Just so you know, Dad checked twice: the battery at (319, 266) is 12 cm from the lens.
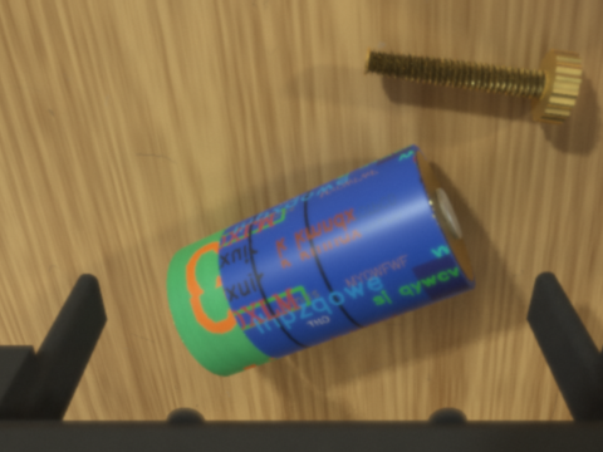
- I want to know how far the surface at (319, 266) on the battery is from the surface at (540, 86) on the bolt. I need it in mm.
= 57
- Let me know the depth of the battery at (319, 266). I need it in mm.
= 120
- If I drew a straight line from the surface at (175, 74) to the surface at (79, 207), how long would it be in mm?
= 46
